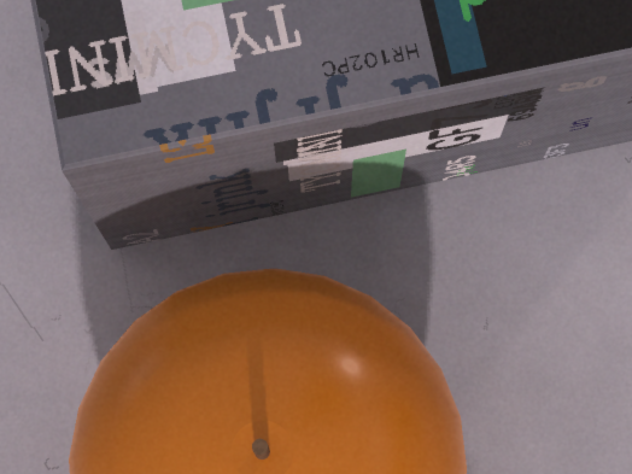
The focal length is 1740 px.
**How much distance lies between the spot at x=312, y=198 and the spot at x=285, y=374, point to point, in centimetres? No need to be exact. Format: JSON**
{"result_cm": 7}

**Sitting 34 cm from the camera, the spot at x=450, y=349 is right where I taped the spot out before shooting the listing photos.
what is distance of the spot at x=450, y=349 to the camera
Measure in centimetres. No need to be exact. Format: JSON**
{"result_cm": 34}

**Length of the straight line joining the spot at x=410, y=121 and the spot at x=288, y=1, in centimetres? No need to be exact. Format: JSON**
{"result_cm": 3}

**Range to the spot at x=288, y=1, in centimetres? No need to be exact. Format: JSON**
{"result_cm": 28}

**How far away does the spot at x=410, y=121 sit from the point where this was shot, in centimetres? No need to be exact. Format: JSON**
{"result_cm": 29}

